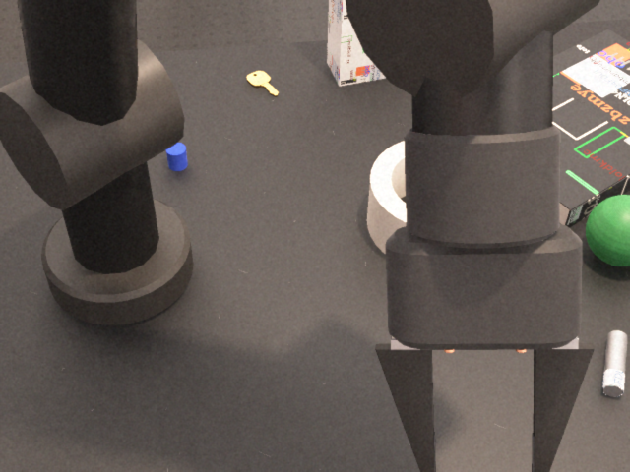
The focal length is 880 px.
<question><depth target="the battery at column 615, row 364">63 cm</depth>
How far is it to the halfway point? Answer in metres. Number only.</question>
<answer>0.315</answer>
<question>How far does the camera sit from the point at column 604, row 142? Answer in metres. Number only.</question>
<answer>0.781</answer>
